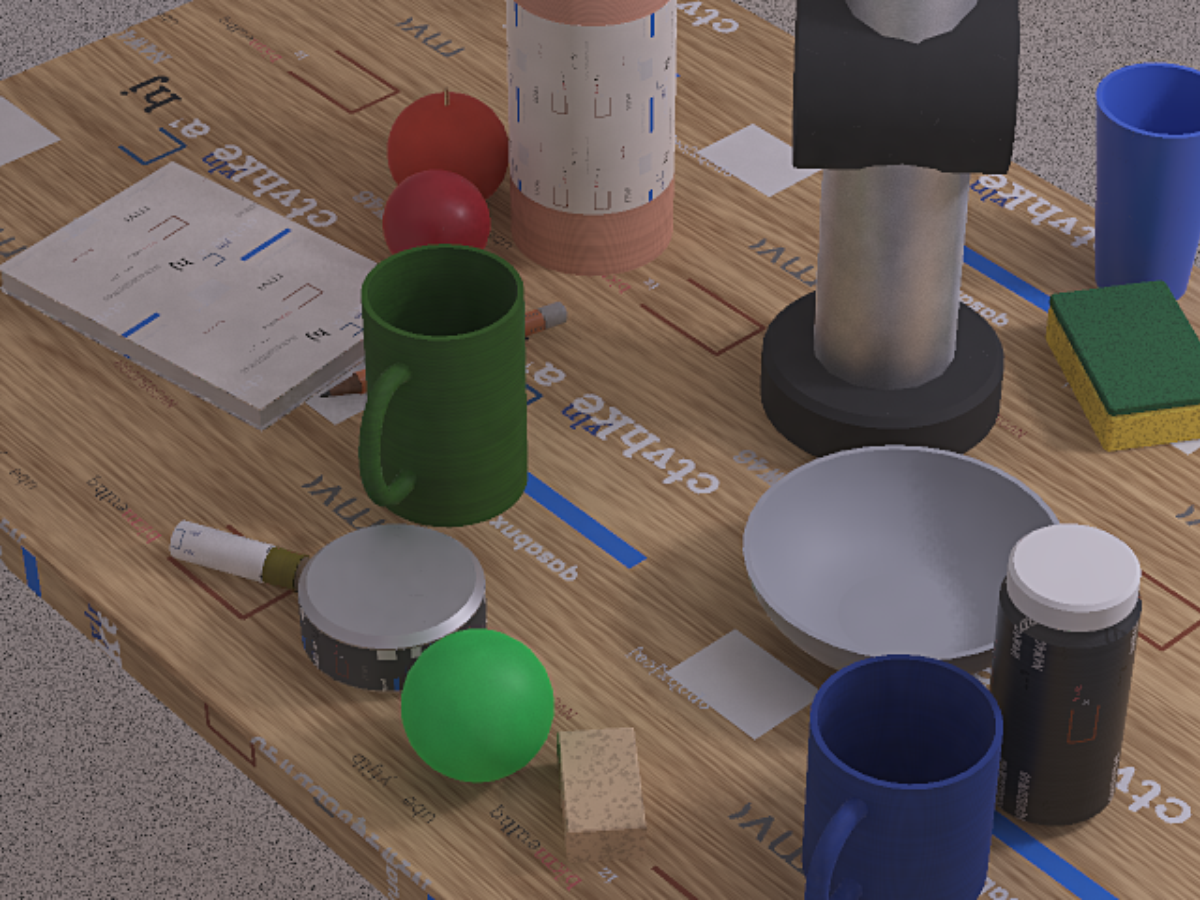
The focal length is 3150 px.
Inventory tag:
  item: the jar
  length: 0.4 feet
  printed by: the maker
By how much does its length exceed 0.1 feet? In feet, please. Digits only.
0.3

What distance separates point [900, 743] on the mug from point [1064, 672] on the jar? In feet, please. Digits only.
0.3

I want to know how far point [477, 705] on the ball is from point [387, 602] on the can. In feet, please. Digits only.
0.3

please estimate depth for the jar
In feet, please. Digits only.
3.9

